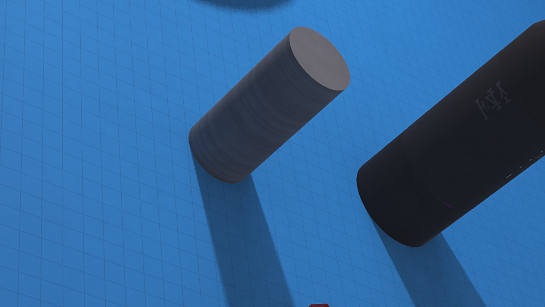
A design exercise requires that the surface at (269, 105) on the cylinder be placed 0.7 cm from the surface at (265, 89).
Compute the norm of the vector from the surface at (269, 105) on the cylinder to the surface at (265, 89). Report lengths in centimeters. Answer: about 0.8 cm
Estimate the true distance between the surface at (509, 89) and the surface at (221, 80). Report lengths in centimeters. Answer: about 16 cm
